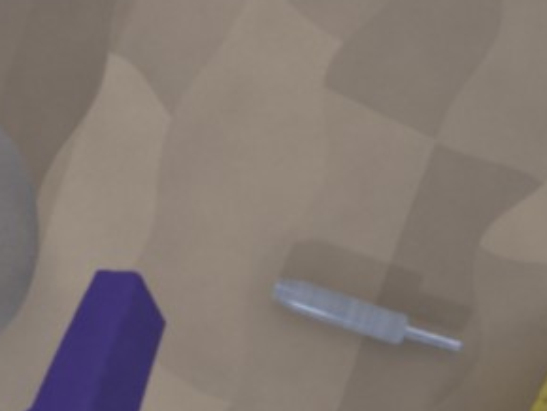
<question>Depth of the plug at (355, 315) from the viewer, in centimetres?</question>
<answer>14.9 cm</answer>
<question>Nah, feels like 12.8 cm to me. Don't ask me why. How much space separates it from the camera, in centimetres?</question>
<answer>14.9 cm</answer>
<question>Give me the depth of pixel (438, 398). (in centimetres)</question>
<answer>15.6 cm</answer>
